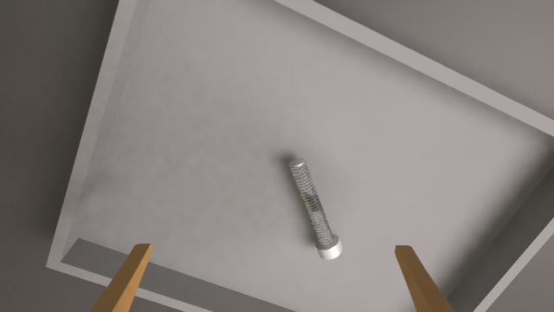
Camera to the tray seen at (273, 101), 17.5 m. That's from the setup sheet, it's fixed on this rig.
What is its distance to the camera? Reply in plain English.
Roughly 17.5 cm. The 17.5 m figure must have the wrong number or unit.
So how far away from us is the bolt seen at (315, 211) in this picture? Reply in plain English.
18.7 cm from the camera.
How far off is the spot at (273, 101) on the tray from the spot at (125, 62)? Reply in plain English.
It's about 6.2 cm.
